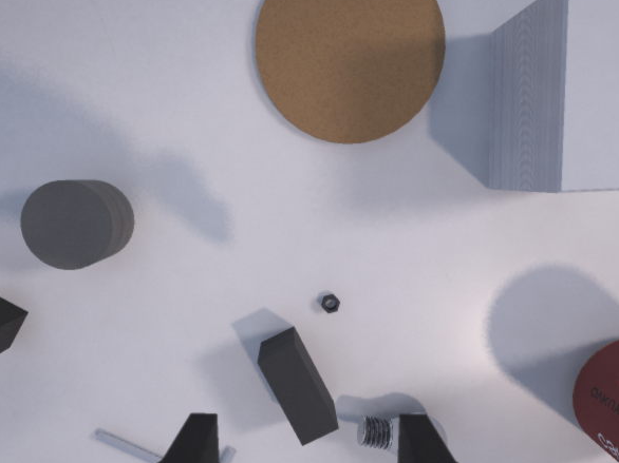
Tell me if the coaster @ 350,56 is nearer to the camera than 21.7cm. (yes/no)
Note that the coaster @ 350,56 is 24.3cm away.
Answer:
No.
